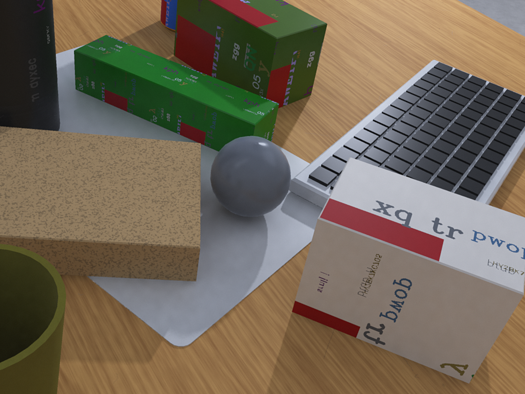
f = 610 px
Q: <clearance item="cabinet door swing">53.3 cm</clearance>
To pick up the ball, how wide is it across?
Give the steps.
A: Depth ≈ 42.0 cm
Opposite edges: (210, 176), (290, 176)
Apparent size = 290 - 210 = 80 px
True size = depth × apparent size / focal length = 42.0 × 80 / 610 = 5.5 cm
